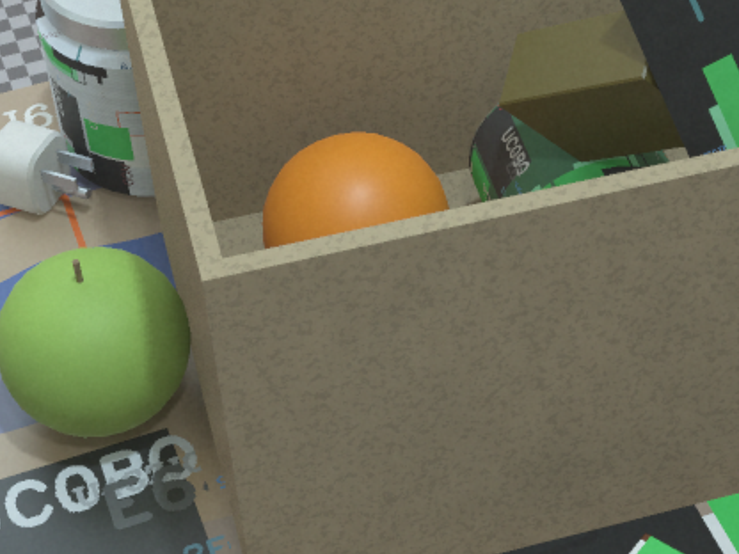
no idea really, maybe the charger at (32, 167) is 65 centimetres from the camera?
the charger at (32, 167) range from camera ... 82.7 centimetres.
